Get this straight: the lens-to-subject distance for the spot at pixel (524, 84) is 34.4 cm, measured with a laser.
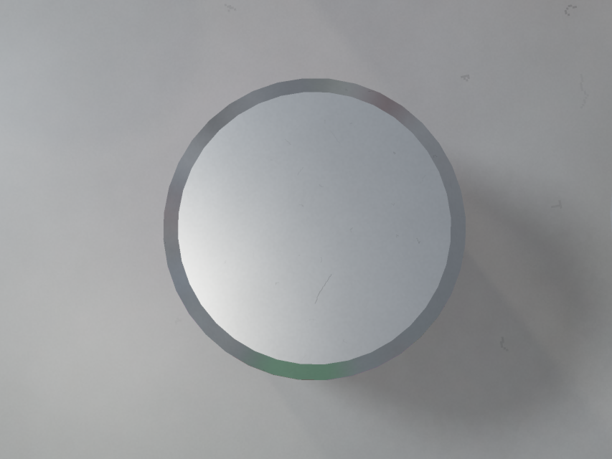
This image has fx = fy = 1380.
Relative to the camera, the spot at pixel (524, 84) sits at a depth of 34.4 cm.
